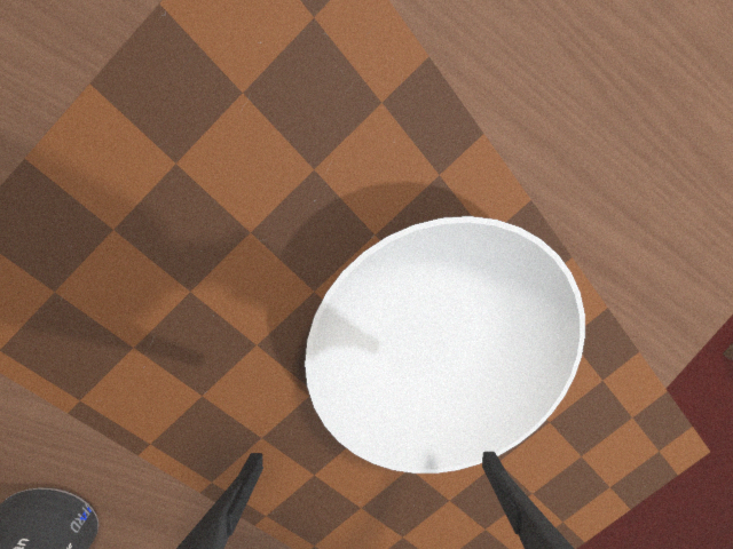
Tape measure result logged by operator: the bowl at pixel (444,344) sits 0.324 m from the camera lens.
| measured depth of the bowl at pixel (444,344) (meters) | 0.324 |
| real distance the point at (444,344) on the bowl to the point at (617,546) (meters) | 2.746 |
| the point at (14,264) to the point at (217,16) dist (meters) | 0.236 |
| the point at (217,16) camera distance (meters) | 0.232 |
